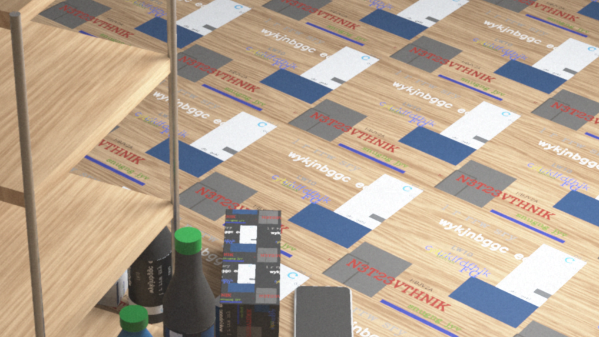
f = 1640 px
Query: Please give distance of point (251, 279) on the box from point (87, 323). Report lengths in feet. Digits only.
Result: 0.7
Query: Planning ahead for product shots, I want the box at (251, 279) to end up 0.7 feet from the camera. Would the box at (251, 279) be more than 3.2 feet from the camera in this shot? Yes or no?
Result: yes
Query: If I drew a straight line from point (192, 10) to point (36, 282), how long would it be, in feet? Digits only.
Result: 3.9
